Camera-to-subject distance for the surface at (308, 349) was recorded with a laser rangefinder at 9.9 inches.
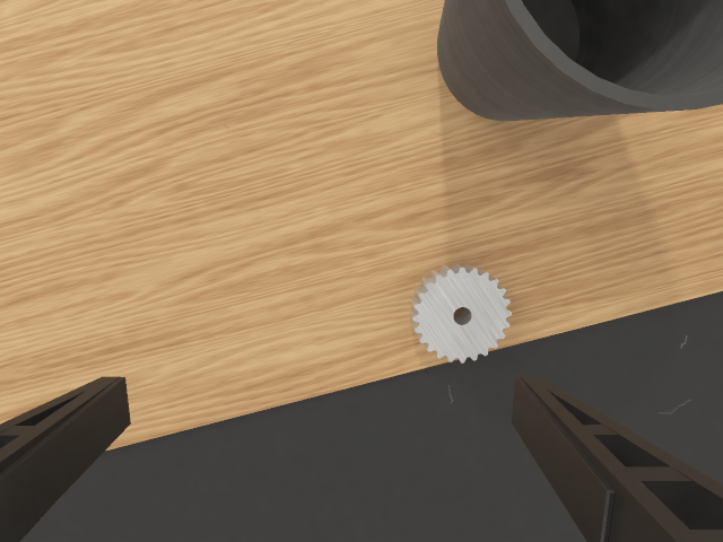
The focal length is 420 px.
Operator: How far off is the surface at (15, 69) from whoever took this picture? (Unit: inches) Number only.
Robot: 8.6
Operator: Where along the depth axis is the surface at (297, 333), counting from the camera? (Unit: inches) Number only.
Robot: 9.8
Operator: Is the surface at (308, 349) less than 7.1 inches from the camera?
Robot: No
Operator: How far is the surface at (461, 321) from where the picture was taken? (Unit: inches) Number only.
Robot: 9.5
